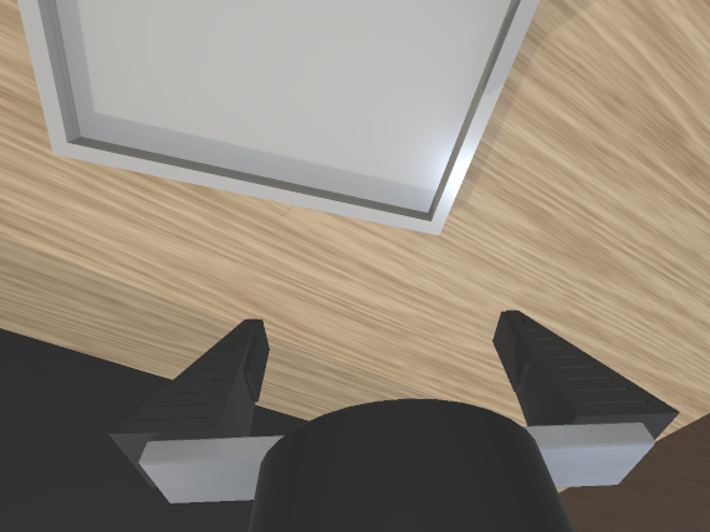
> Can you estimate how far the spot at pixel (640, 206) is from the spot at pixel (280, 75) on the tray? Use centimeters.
The distance is about 20.6 centimeters.
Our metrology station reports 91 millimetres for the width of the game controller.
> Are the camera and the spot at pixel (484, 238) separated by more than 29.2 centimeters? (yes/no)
no
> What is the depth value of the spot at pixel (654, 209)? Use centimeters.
Estimated at 20.2 centimeters.
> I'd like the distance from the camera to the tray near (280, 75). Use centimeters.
That's 15.9 centimeters.
